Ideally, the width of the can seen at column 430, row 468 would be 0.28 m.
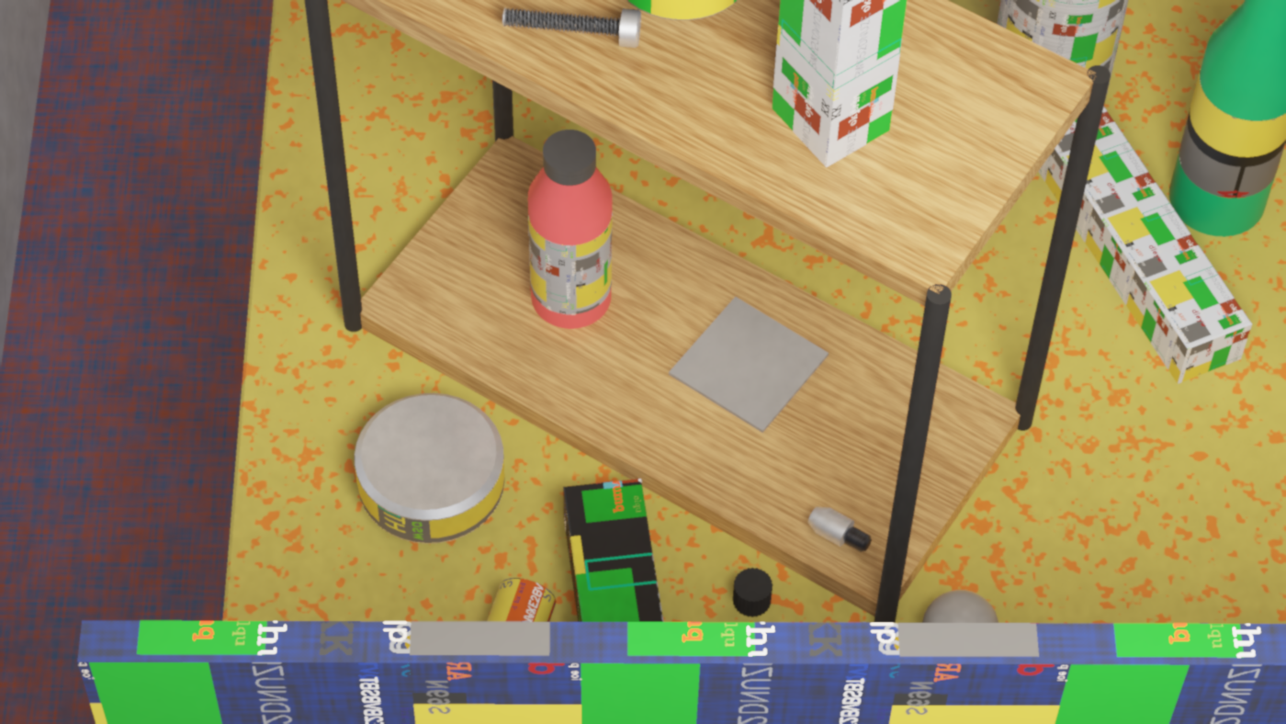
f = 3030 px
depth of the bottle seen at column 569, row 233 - 1.72 m
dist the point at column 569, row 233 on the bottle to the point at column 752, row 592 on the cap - 0.23 m
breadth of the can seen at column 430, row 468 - 0.08 m
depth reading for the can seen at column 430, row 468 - 1.72 m
